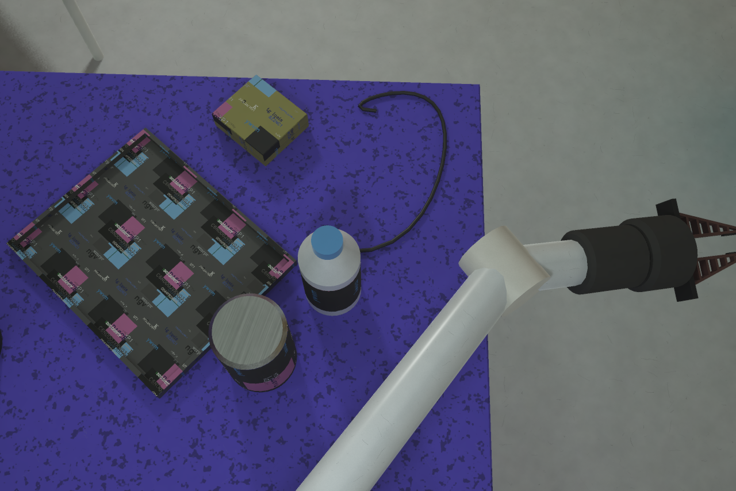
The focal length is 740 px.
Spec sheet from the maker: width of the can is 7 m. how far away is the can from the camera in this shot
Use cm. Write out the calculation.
7 m can't be right, so I'll go by the picture.
True size ≈ 7.0 cm
Edge pixels: (219, 360), (288, 326)
Apparent size = √((288 − 219)² + (360 − 326)²) = 77 px
Distance = focal length × true size / apparent size = 740 × 7.0 / 77 = 67.3 cm
